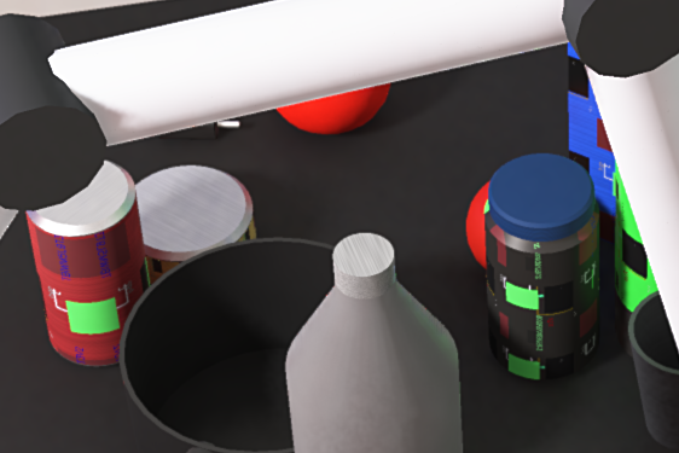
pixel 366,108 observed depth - 2 m.
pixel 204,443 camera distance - 1.7 m.
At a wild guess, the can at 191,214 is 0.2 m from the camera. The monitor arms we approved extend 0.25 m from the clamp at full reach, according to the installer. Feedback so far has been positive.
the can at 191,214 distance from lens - 1.9 m.
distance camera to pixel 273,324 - 1.9 m.
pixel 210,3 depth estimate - 2.1 m.
